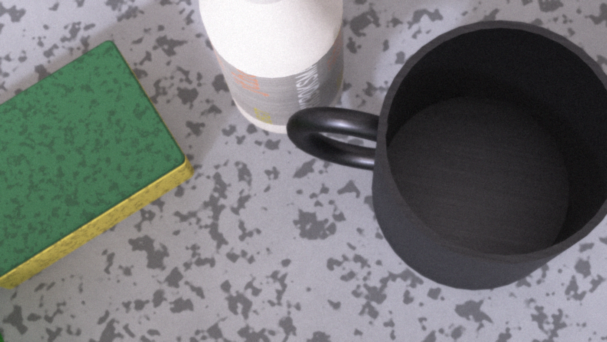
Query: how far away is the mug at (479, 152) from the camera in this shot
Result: 47.3 centimetres.
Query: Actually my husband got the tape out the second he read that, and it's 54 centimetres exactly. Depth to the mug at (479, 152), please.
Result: 54 centimetres.
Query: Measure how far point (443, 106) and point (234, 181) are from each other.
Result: 11.4 centimetres.
